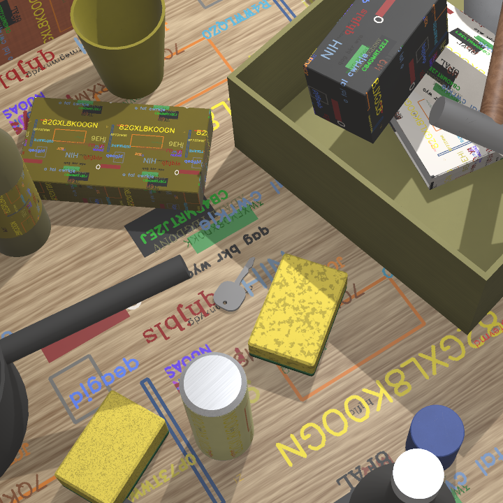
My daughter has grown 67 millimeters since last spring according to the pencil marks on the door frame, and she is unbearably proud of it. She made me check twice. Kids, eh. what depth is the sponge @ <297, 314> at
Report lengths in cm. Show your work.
True span ~ 6.5 cm
Endpoints: (264, 301), (331, 326)
Span in pixels = sqrt((331 - 264)**2 + (326 - 301)**2) = 72 px
Focal length ~ 1080 px
Depth = focal length * true span / span in pixels = 1080 * 6.5 / 72 = 97.5 cm
